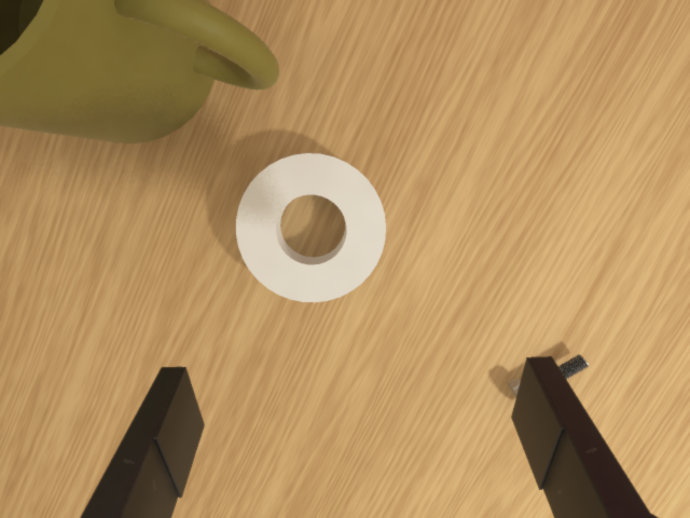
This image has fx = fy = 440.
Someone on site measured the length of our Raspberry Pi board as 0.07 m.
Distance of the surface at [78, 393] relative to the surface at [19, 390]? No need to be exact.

A straight line from the surface at [19, 390] to the surface at [78, 393] would be 0.03 m long.

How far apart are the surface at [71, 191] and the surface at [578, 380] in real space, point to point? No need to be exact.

Measured in 3D, the distance from the surface at [71, 191] to the surface at [578, 380] is 0.28 m.

